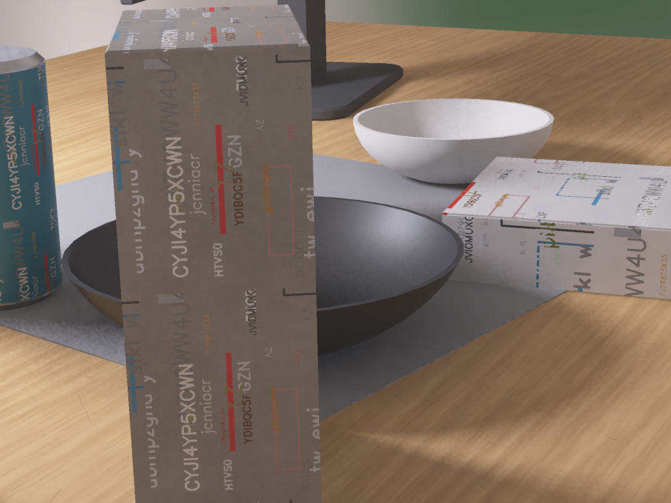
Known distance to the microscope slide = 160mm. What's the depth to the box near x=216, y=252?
422mm

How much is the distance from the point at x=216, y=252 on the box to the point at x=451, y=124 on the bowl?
567mm

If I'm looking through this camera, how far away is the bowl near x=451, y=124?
969mm

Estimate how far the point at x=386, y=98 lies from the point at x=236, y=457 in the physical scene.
763mm

